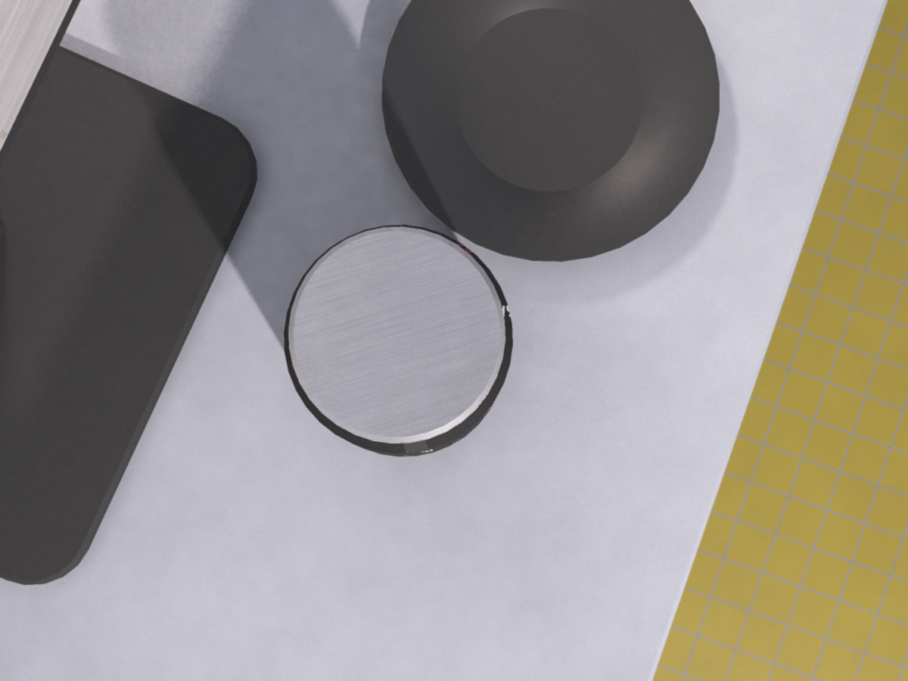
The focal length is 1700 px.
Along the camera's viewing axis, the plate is 29.4 inches out.
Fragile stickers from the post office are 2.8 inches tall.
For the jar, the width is 3.4 inches.
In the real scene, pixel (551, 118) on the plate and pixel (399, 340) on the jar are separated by 6.5 inches, point to point.
